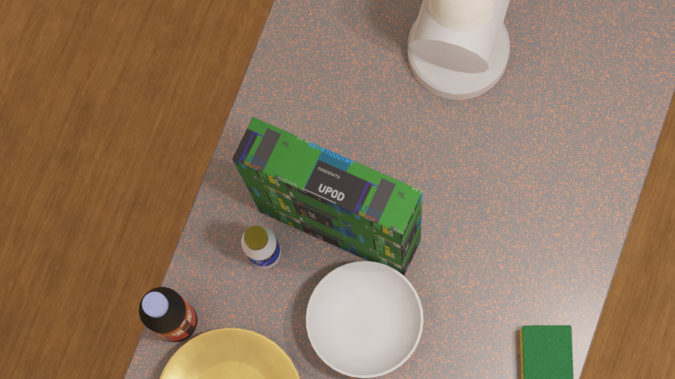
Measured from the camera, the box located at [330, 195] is 1.55 m away.
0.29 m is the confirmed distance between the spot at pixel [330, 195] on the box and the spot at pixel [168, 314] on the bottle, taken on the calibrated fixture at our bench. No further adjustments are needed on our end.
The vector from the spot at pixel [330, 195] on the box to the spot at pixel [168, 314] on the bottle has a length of 0.29 m.
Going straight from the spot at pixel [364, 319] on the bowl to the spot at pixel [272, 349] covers 0.13 m.
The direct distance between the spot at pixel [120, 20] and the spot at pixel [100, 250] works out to 0.5 m.
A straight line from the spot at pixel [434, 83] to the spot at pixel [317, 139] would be 0.18 m long.
